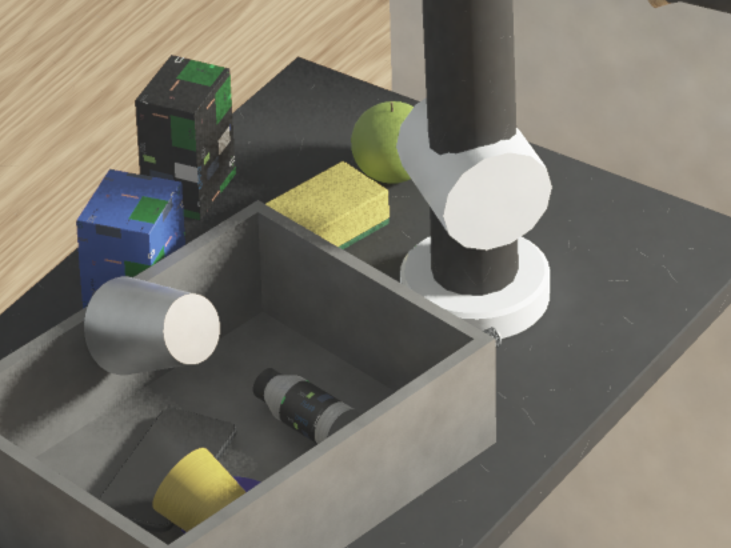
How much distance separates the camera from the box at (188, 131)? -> 427 cm
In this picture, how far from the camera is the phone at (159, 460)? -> 403 cm
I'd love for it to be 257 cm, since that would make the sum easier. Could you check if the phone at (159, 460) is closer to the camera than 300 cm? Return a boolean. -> False
